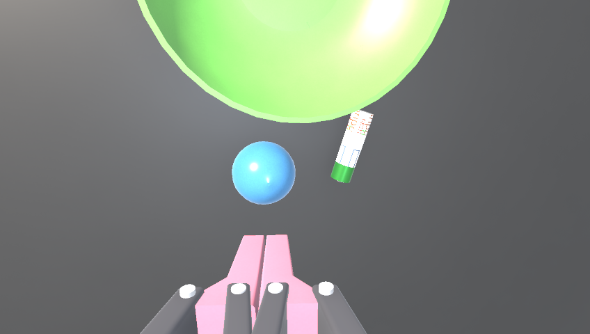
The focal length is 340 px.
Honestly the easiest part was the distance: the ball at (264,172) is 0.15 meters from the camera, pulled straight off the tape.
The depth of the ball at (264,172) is 0.15 meters.
